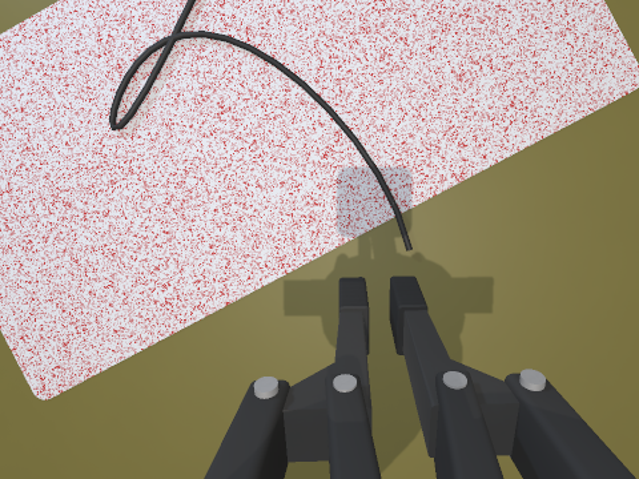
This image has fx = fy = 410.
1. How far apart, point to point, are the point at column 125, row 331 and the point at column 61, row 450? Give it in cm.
12.5 centimetres
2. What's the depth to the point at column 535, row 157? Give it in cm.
33.9 centimetres
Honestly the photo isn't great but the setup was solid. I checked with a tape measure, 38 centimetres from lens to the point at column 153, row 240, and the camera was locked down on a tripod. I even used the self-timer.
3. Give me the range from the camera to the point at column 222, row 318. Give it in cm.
37.4 centimetres
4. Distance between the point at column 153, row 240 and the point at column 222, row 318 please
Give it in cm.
9.4 centimetres
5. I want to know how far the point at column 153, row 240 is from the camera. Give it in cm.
38 centimetres
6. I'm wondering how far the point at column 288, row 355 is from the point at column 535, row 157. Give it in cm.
27.7 centimetres
